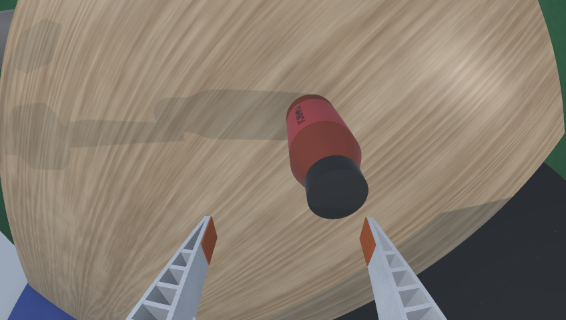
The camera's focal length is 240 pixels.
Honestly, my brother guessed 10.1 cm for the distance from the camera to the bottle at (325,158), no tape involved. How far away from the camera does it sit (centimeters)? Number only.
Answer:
11.5
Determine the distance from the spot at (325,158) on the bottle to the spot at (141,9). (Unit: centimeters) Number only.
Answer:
19
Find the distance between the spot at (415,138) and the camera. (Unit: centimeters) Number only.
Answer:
21.5
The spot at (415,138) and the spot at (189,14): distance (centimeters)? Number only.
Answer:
23.3
